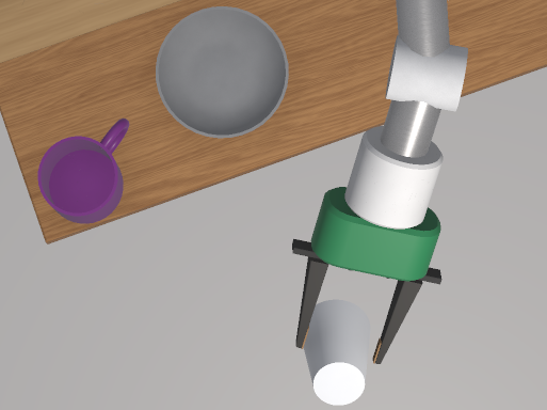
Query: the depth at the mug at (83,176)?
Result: About 2.03 metres.
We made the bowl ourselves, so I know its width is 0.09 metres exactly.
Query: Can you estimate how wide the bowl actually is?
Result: 0.09 metres.
